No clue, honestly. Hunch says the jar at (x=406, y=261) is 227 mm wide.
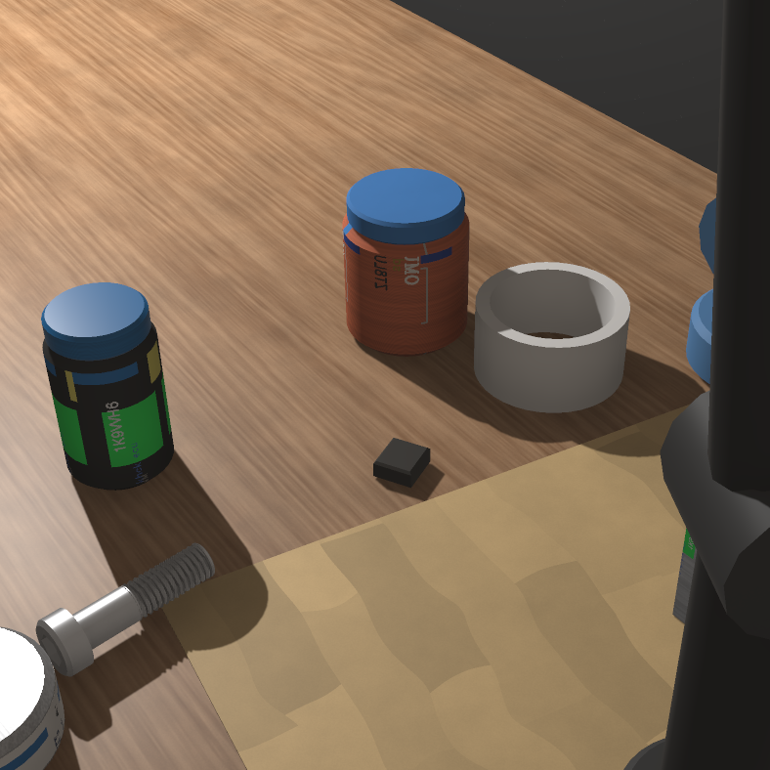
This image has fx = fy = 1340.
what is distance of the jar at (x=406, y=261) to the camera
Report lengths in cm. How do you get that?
Actual size ~ 7.6 cm
Opposite edges: (344, 262), (468, 262)
Size in the image = 468 - 344 = 124 px
Depth = focal length * actual size / size in the image = 1340 * 7.6 / 124 = 82.1 cm
